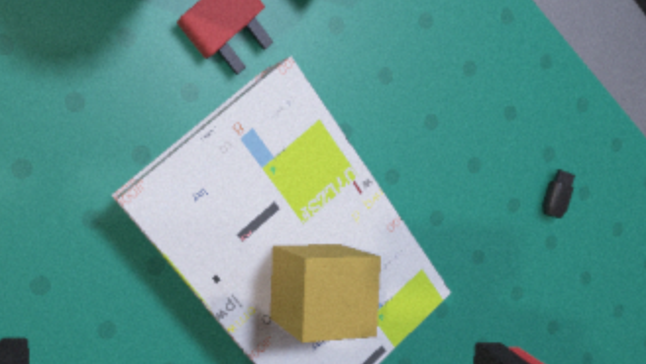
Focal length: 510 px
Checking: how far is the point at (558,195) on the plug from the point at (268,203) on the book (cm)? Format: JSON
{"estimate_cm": 22.7}

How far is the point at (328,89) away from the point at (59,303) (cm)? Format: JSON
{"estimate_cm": 20.2}

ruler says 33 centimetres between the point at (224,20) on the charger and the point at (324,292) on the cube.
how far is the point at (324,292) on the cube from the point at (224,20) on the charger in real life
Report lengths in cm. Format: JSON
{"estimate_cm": 33}

